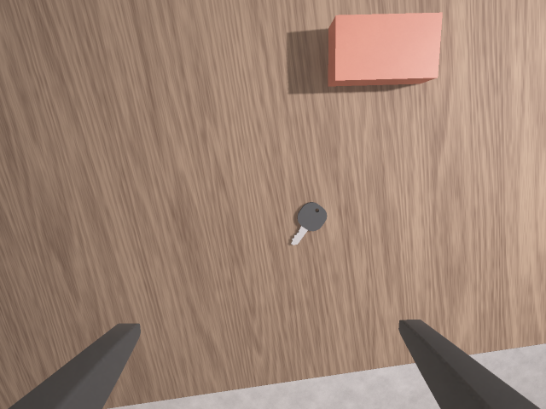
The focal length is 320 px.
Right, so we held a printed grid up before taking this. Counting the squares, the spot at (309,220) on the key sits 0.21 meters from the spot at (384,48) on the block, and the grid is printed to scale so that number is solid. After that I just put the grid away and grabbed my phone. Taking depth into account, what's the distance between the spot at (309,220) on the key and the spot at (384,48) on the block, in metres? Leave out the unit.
0.21
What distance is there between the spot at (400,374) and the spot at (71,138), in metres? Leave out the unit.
1.814
